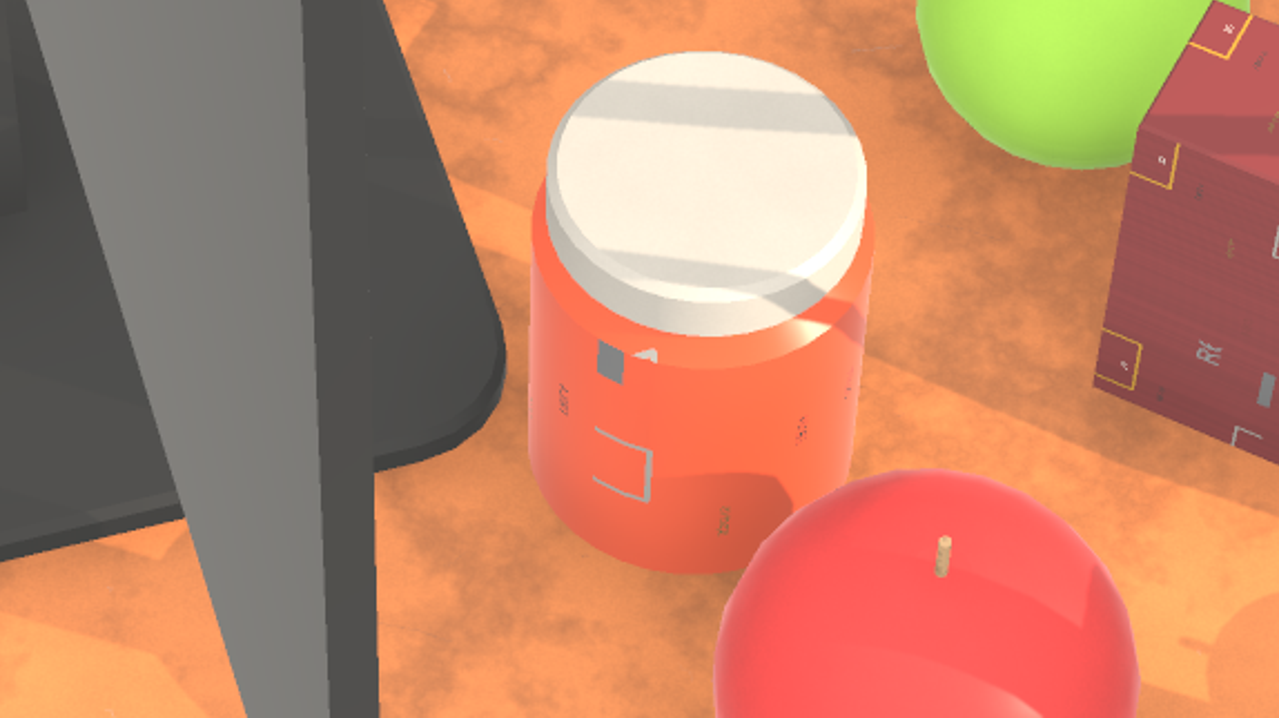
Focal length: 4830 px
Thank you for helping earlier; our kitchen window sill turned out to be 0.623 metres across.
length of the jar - 0.112 metres
